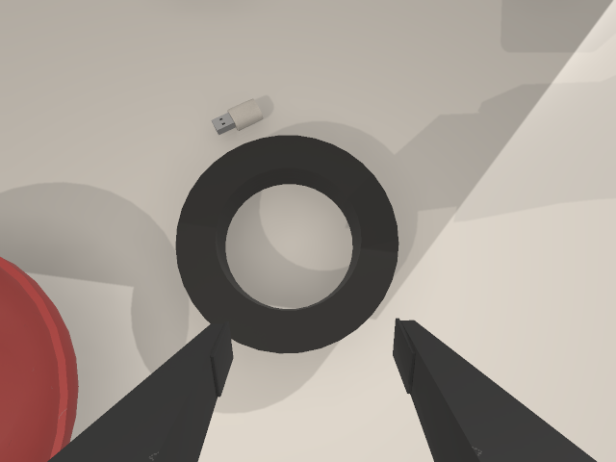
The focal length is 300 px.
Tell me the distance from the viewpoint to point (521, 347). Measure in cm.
17.3

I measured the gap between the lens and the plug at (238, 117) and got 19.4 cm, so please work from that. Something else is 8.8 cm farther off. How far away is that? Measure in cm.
28.2

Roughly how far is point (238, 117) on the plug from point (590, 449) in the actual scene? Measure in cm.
28.5

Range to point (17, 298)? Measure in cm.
16.1

